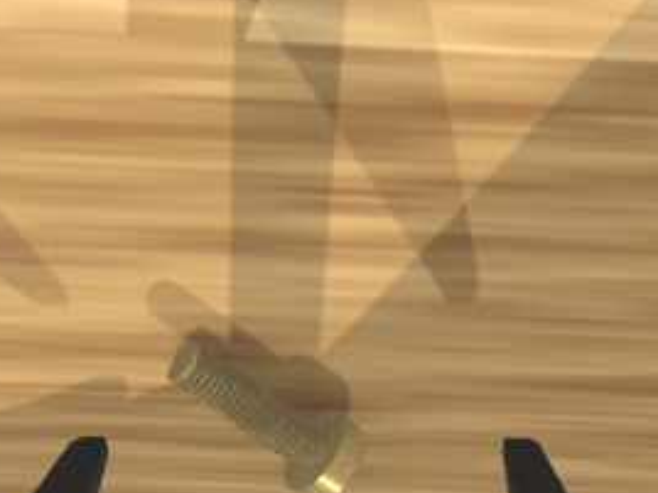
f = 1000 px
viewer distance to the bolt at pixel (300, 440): 6.7 in
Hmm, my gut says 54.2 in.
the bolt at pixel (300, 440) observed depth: 6.7 in
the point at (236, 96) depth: 5.7 in
